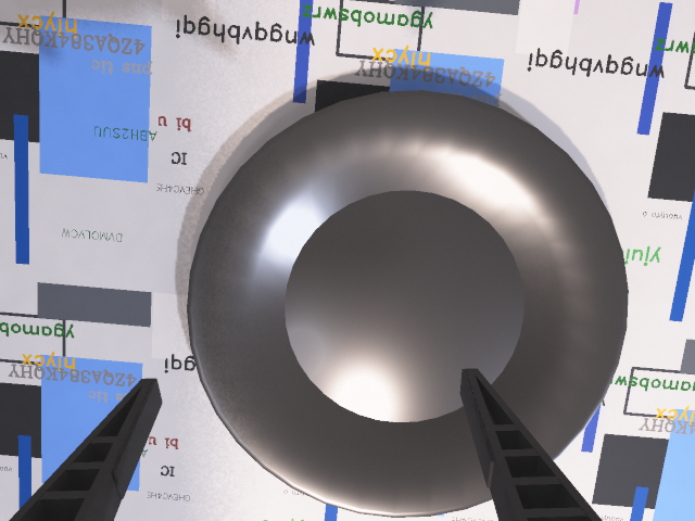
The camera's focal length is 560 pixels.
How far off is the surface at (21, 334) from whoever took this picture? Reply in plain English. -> Approximately 300 mm.
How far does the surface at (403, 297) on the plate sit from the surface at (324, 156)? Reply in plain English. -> approx 84 mm
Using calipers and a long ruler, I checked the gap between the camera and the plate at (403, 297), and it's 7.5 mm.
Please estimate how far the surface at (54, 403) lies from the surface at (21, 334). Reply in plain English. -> Around 42 mm.
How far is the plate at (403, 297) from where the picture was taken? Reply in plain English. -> It looks closer to 292 mm, so I'd double-check that 7.5 mm.
